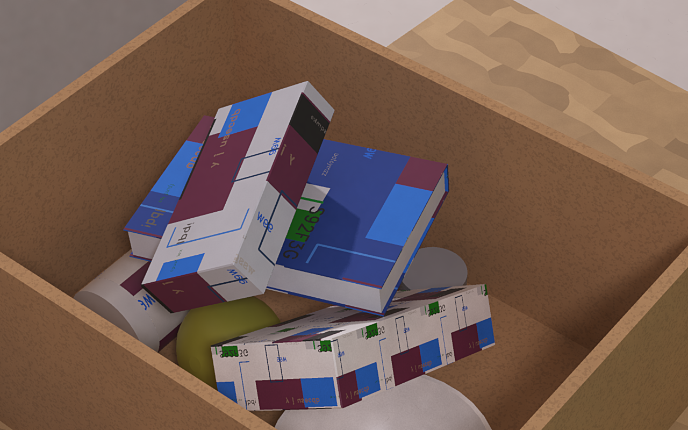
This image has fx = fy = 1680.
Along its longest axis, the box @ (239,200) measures 153 millimetres.
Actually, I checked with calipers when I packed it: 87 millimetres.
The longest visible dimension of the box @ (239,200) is 87 millimetres.
